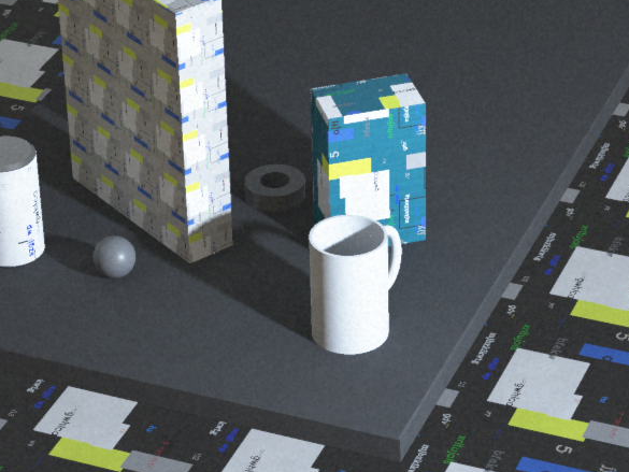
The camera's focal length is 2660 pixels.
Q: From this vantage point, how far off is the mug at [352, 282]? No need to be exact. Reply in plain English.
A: Measured from the camera, the mug at [352, 282] is 252 centimeters away.
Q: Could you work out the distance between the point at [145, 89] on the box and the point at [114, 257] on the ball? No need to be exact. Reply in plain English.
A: A straight line from the point at [145, 89] on the box to the point at [114, 257] on the ball would be 17 centimeters long.
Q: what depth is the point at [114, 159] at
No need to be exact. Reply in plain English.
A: The camera sees the point at [114, 159] at a depth of 276 centimeters.
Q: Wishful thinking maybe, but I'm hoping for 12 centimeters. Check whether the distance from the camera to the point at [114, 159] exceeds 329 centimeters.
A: nope
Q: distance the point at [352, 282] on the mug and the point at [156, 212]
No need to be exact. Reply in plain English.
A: Taking depth into account, the point at [352, 282] on the mug and the point at [156, 212] are 29 centimeters apart.
